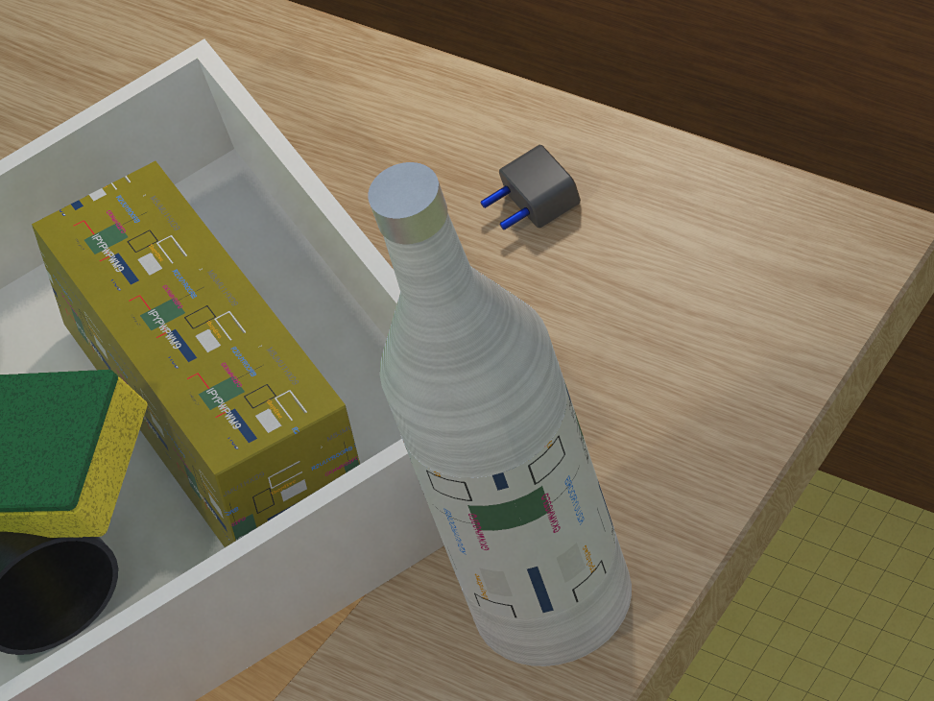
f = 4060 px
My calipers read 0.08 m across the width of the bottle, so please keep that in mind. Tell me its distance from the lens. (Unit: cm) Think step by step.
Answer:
Real span = 8.0 cm (given)
Opposite edges: (403, 440), (566, 385)
Apparent span = √((566 − 403)² + (440 − 385)²) = 172 px
Depth = focal length × real span ÷ apparent span = 4060 × 8.0 ÷ 172 = 188.8 cm
